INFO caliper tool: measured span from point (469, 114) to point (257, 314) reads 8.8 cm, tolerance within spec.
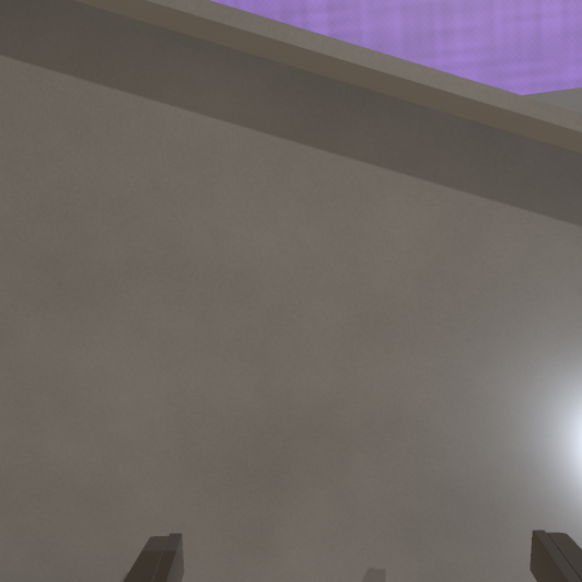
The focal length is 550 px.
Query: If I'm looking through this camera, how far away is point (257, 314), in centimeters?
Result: 17.7 cm
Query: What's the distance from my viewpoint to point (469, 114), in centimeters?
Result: 15.9 cm
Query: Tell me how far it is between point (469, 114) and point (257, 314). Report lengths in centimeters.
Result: 8.8 cm
